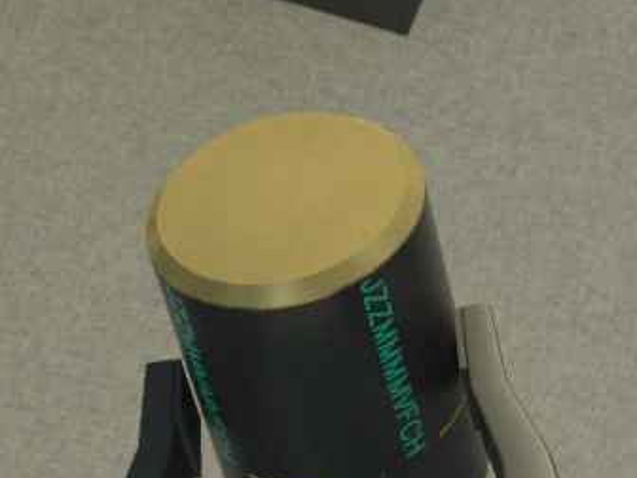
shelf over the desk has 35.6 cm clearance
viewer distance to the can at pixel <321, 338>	71.6 cm
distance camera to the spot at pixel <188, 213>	73.5 cm
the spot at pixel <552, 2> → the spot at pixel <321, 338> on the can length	155.5 cm
